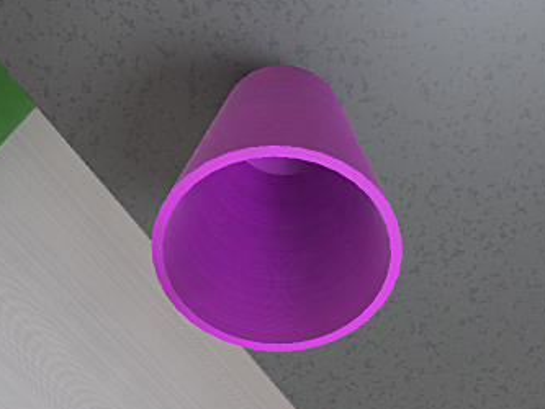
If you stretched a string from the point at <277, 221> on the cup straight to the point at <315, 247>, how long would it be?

around 2.3 centimeters

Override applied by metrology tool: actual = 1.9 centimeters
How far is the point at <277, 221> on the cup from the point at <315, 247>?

1.9 centimeters

